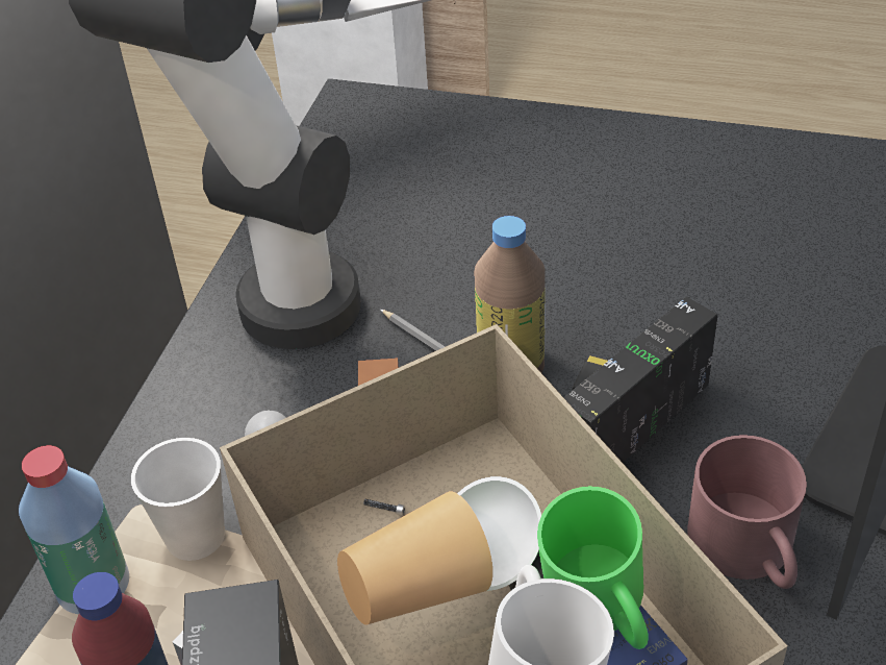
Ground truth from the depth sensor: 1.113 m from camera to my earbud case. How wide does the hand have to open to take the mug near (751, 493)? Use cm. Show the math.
Depth: about 99.2 cm
Edge pixels: (691, 504), (799, 515)
Apparent size = sqrt((799 - 691)^2 + (515 - 504)^2) = 109 px
Focal length: about 1220 px
True size = depth * apparent size / focal length = 99.2 * 109 / 1220 = 8.9 cm
